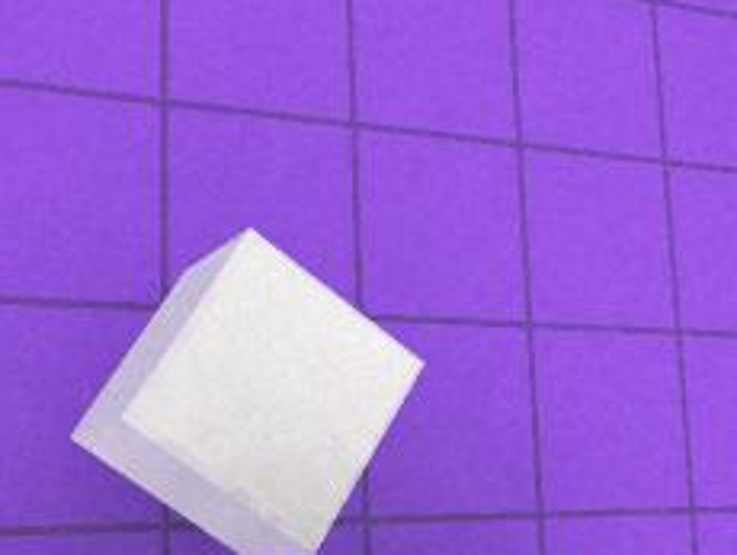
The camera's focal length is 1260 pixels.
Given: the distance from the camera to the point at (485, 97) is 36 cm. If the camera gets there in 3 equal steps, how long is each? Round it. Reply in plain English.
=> Going by the figure you gave, it's 12 cm.
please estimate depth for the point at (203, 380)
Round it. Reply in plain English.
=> The camera is 26 cm from the point at (203, 380).
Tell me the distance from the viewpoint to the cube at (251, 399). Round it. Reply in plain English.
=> That's 26 cm.
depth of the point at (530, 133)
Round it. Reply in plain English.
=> The depth is 36 cm.
